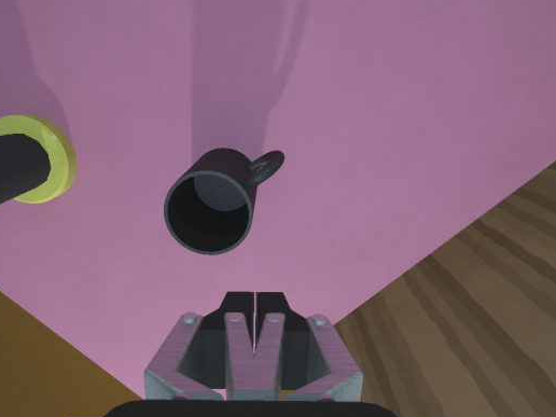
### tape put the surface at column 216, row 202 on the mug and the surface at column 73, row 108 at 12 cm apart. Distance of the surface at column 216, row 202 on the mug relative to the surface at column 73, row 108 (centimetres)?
12 cm.

